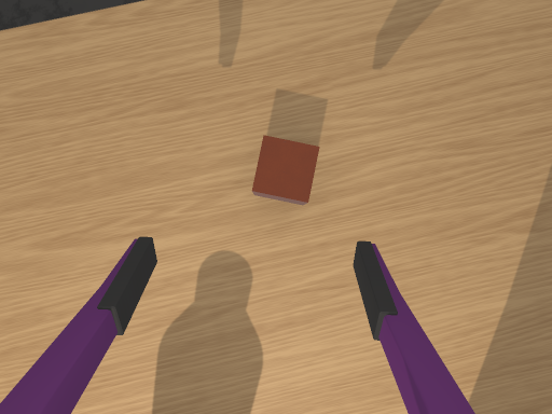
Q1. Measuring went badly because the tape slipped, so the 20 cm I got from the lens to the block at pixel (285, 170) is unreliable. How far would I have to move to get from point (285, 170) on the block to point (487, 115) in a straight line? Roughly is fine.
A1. Somewhere around 18 cm.

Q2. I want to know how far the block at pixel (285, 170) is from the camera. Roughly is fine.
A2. I'd estimate 24 cm.

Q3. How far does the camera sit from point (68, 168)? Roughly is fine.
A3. Around 28 cm.

